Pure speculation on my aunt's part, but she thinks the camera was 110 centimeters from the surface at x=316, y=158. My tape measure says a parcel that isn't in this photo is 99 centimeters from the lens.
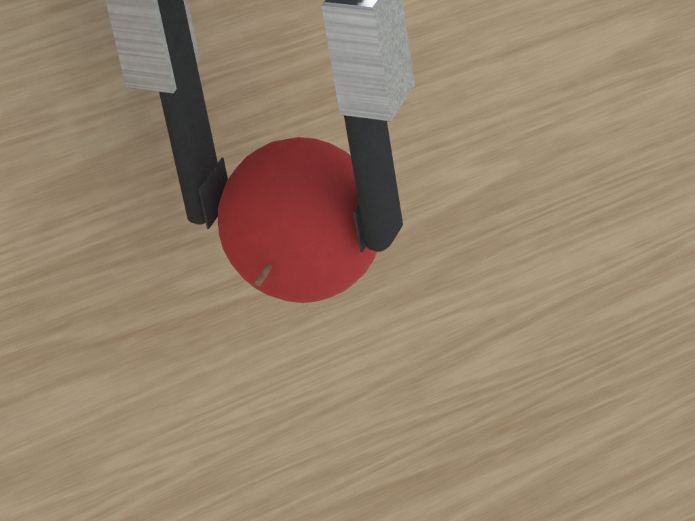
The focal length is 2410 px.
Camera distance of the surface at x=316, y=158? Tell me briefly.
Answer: 90.3 centimeters from the camera.
